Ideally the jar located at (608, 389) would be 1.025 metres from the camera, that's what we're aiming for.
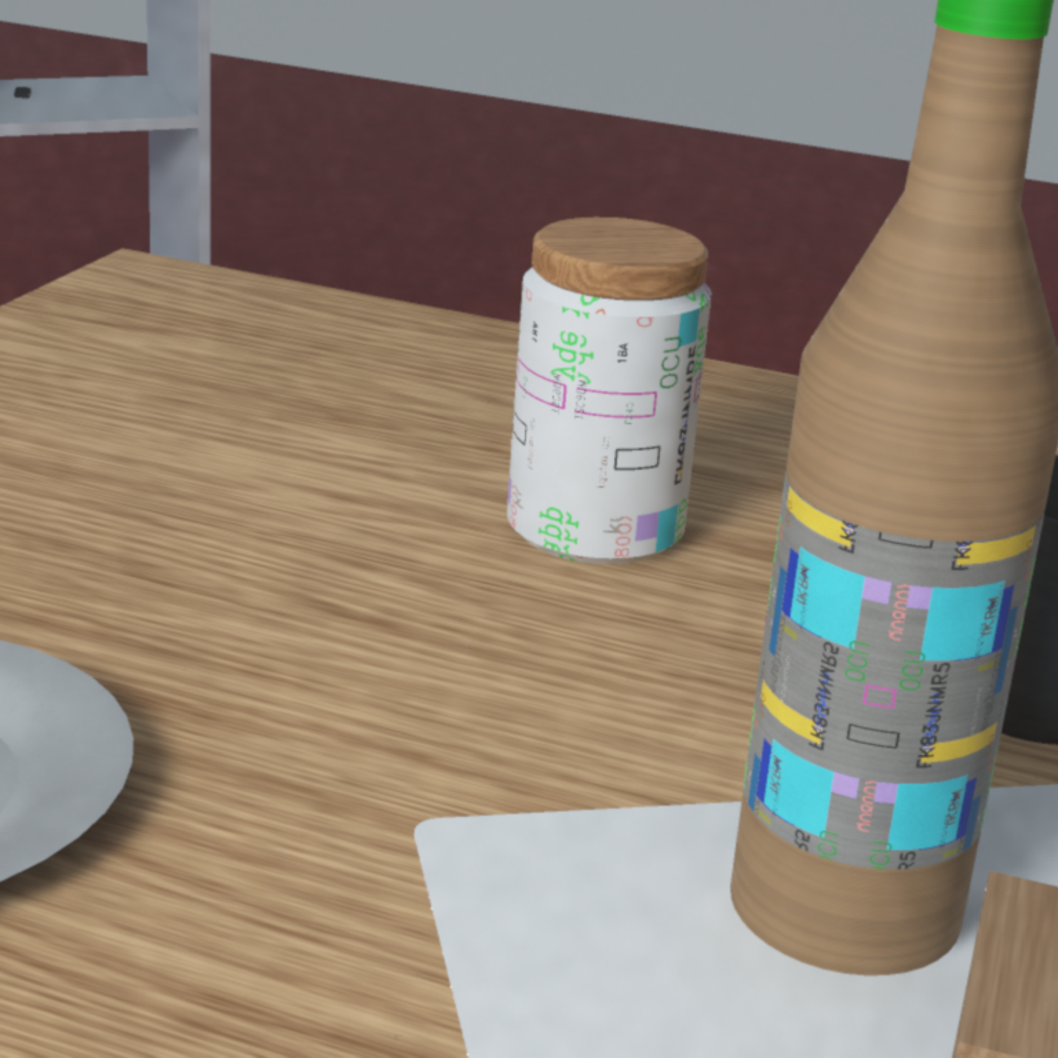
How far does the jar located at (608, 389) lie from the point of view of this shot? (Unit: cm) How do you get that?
Real size ≈ 15.0 cm
Endpoints: (586, 562), (624, 219)
Size in pixels = √((624 - 586)² + (562 - 219)²) = 345 px
Focal length ≈ 1930 px
Depth = focal length · real size / size in pixels = 1930 · 15.0 / 345 = 83.9 cm
